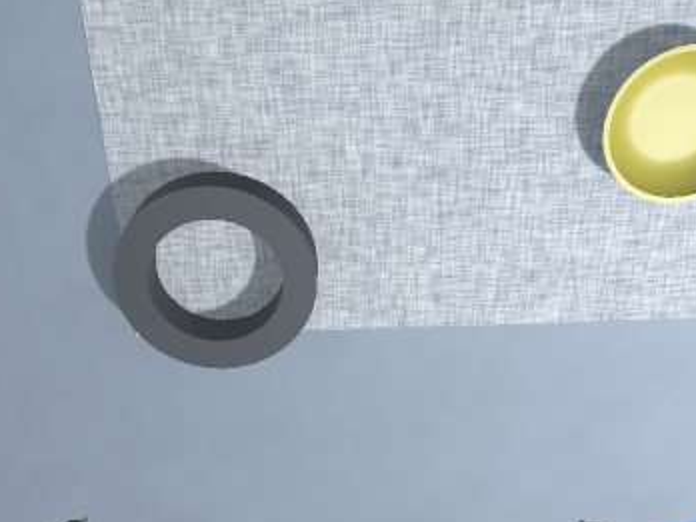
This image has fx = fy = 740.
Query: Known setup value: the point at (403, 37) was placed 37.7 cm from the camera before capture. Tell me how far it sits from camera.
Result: 37.7 cm.
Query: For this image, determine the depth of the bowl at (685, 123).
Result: ~39.7 cm.
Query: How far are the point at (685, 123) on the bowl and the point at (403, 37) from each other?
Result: ~15.8 cm.
